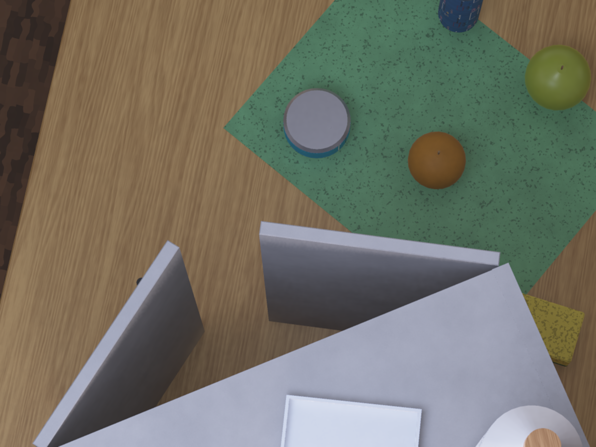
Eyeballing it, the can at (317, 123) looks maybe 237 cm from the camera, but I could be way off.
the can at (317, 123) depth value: 255 cm
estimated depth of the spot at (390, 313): 201 cm
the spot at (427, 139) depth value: 252 cm
